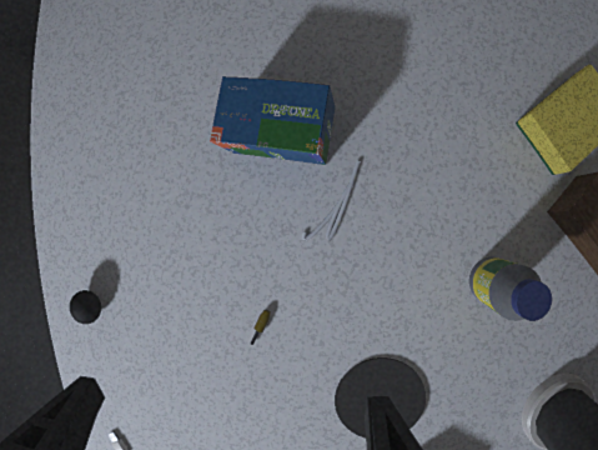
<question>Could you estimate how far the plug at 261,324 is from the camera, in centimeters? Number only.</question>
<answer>38.8</answer>
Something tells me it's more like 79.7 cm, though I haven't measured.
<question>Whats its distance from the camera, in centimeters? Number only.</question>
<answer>38.8</answer>
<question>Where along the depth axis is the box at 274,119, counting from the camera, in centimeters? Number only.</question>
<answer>32.6</answer>
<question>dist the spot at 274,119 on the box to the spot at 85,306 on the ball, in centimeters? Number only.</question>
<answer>28.8</answer>
